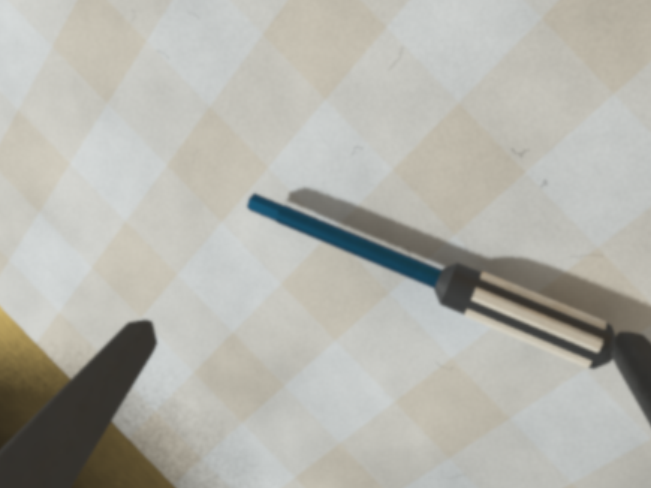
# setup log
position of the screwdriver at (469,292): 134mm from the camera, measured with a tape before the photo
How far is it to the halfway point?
67mm
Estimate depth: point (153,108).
168mm
